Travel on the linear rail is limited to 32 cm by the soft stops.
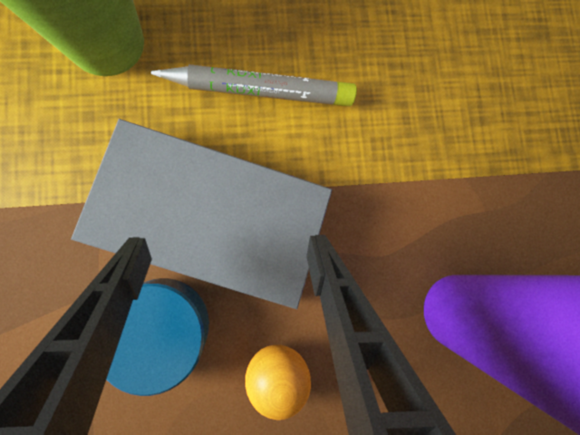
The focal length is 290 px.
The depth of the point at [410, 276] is 20.3 cm.
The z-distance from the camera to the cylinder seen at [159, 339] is 14.6 cm.
